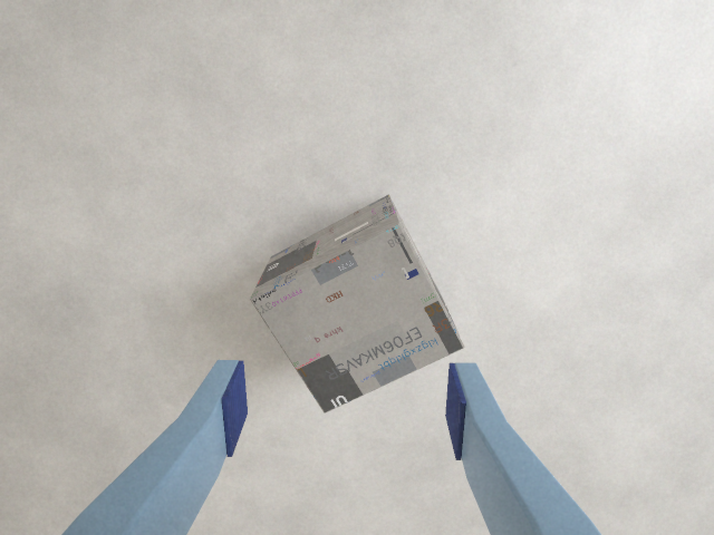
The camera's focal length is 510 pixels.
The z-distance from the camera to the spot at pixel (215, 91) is 26 centimetres.
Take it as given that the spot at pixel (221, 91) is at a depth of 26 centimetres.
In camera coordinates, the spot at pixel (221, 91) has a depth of 26 centimetres.
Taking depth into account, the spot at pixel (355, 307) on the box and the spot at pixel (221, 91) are 13 centimetres apart.
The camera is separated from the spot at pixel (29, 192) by 28 centimetres.
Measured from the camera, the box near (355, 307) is 23 centimetres away.
